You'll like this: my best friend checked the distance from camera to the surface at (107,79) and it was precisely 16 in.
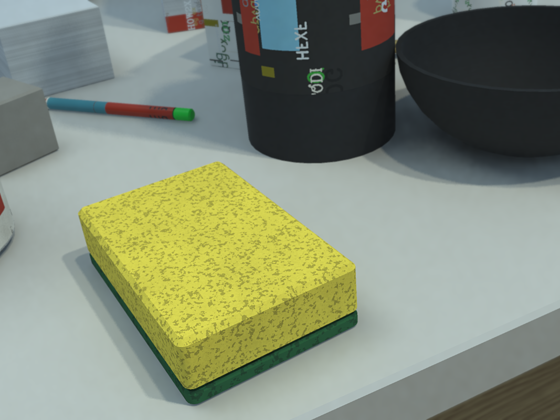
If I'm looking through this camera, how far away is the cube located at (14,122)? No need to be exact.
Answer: 12 in
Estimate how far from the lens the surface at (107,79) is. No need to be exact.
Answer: 16 in
